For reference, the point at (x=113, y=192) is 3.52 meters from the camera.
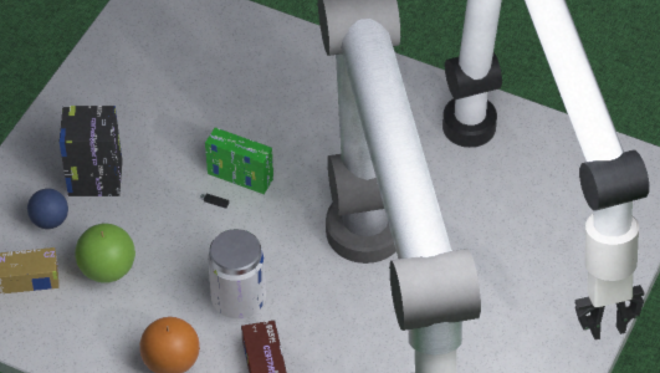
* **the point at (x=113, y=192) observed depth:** 3.52 meters
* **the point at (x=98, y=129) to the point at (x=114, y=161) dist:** 0.06 meters
